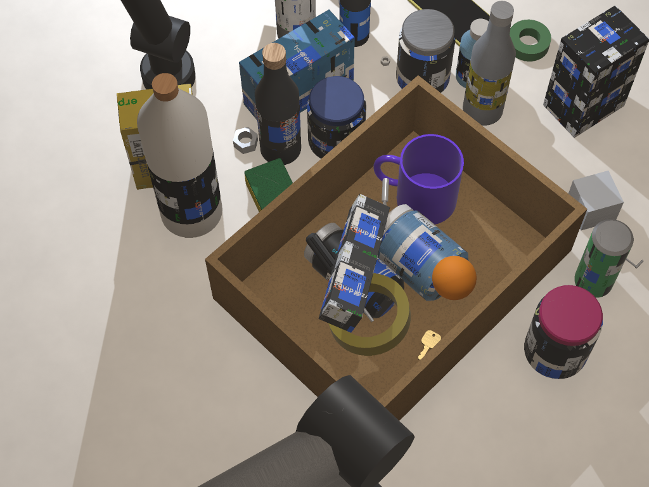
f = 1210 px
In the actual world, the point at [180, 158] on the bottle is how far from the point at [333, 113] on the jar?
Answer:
Around 0.8 feet.
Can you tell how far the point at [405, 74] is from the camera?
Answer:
Around 5.8 feet.
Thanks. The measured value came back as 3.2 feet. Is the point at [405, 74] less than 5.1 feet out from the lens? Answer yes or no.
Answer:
Yes.
